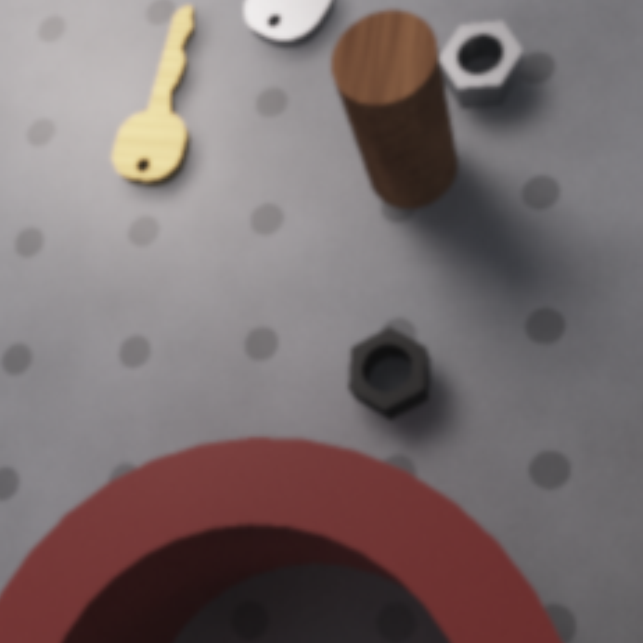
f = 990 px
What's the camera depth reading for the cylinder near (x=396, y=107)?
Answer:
7.7 inches
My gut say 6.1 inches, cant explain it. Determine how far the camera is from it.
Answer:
7.7 inches
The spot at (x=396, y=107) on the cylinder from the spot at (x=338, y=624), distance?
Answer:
4.1 inches
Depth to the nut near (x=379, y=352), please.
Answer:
8.5 inches
